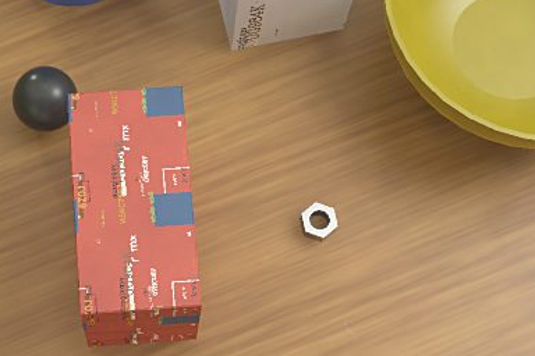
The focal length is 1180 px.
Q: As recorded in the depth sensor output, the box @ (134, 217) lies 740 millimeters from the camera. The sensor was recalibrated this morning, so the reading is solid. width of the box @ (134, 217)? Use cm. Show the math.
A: Depth ≈ 74.0 cm (from the question)
Endpoints: (74, 220), (192, 212)
Size in the image = sqrt((192 - 74)^2 + (220 - 212)^2) = 118 px
Actual size = depth * size in the image / focal length = 74.0 * 118 / 1180 = 7.4 cm
